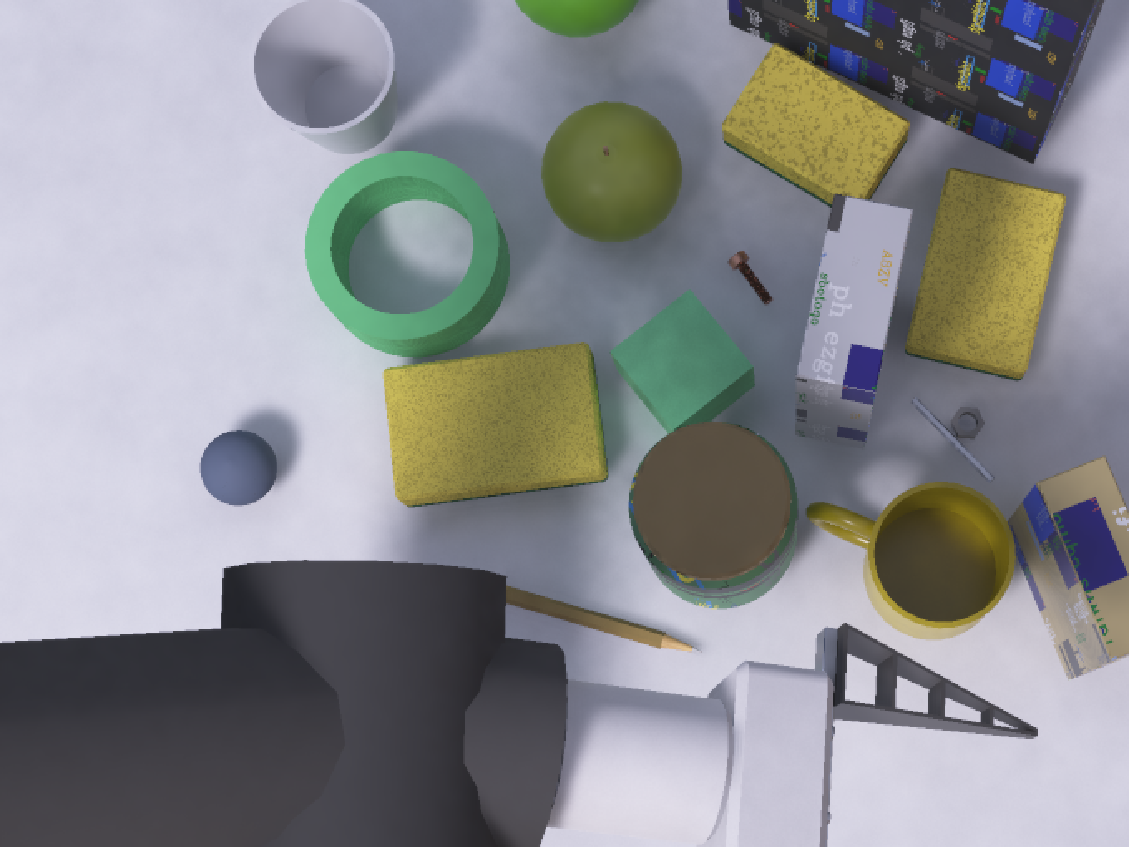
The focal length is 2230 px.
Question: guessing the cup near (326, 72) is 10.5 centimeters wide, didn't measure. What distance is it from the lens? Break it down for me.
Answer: Real size ≈ 8.2 cm
Edges: (261, 28), (397, 107)
Size in pixels = √((397 − 261)² + (107 − 28)²) = 157 px
Depth = focal length × real size ÷ size in pixels = 2230 × 8.2 ÷ 157 = 116.5 cm
